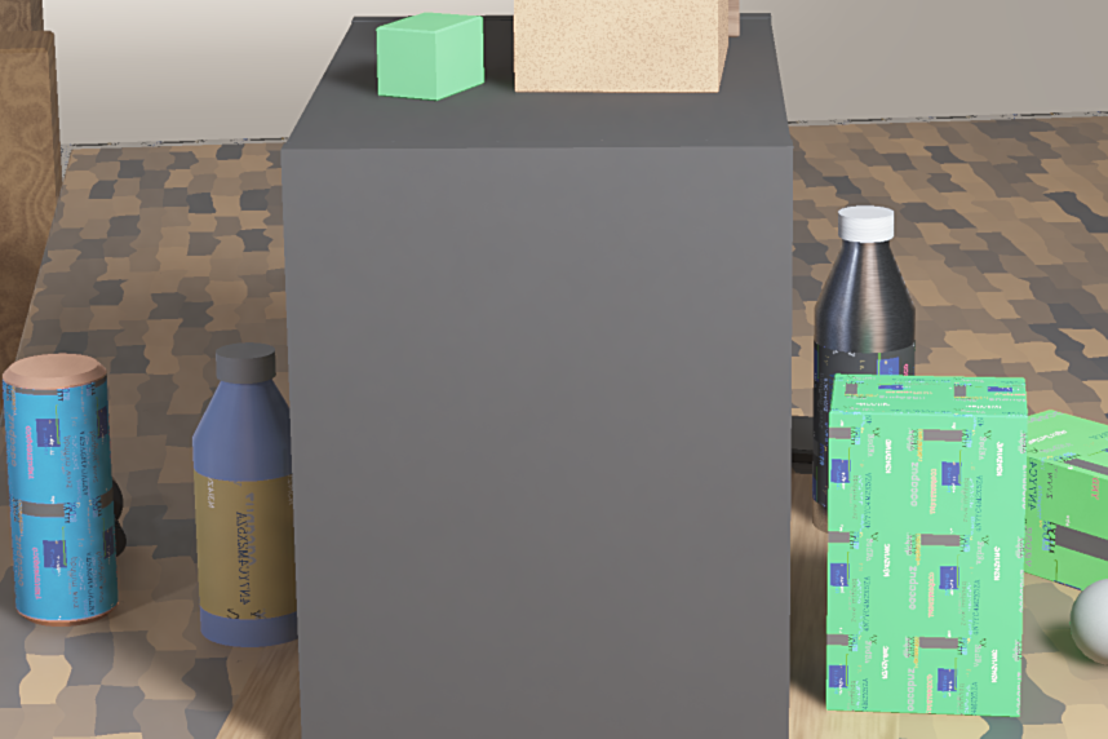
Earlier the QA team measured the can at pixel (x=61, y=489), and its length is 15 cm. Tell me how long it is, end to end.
15 cm
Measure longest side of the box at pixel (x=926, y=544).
17 cm
